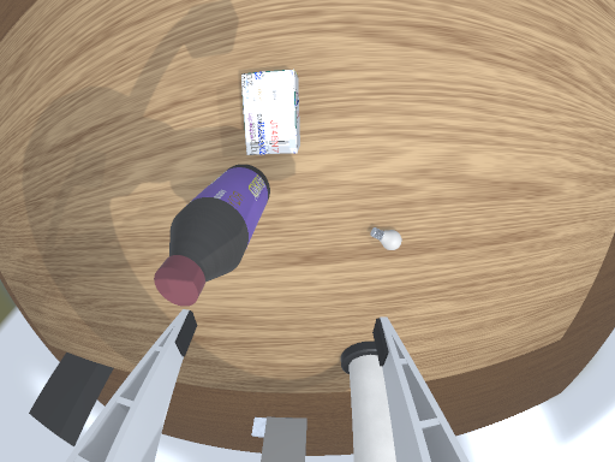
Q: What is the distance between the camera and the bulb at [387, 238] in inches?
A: 11.5 inches
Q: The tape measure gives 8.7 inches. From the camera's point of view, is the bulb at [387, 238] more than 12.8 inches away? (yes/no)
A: No
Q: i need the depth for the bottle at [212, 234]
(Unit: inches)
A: 4.9 inches
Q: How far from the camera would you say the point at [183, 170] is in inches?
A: 8.4 inches
